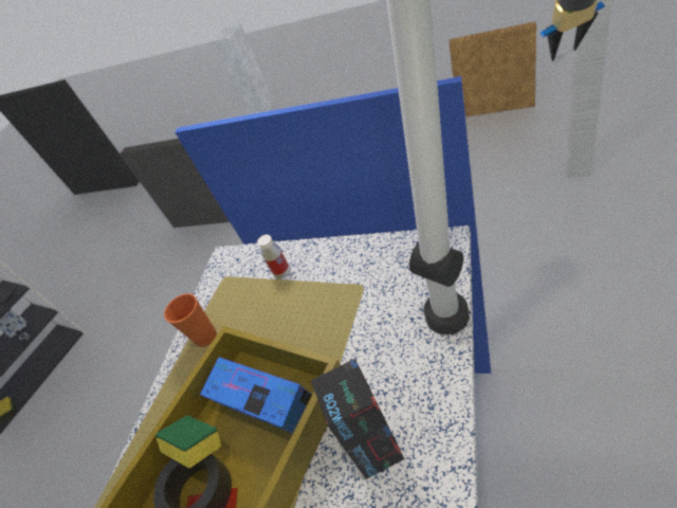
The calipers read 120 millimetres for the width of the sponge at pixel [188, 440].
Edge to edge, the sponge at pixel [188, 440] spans 120 millimetres.
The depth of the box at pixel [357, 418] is 826 millimetres.
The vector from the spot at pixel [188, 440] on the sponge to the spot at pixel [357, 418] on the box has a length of 427 millimetres.
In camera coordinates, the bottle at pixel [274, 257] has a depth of 1422 millimetres.
